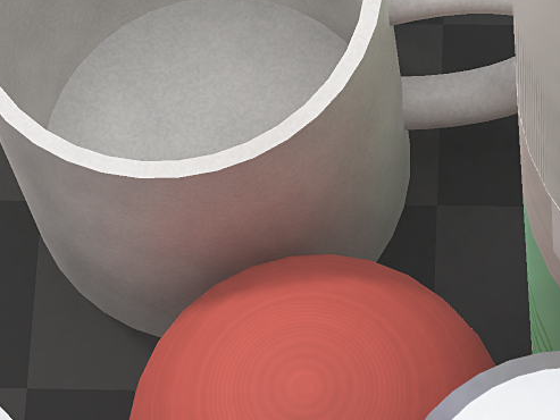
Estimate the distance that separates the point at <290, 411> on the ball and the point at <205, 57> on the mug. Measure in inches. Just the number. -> 4.5
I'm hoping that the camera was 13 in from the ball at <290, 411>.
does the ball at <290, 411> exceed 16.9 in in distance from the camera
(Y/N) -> Y.
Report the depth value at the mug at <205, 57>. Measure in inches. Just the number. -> 24.4
